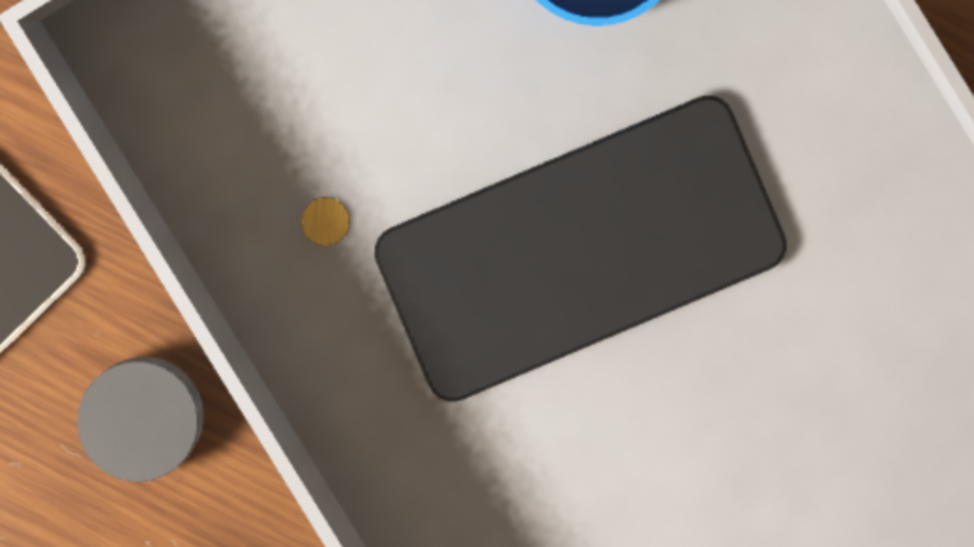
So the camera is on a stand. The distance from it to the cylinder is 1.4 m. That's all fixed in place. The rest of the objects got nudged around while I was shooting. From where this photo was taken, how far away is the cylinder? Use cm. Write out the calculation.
Depth = 140.0 cm (as stated)
So the depth is 140.0 cm.
